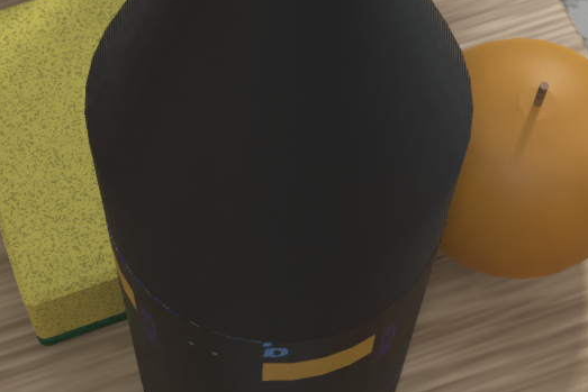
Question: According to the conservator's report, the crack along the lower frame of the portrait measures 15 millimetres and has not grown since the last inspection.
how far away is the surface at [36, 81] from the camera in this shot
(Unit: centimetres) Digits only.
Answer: 44.1

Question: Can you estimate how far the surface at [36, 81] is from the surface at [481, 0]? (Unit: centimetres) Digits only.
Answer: 16.7

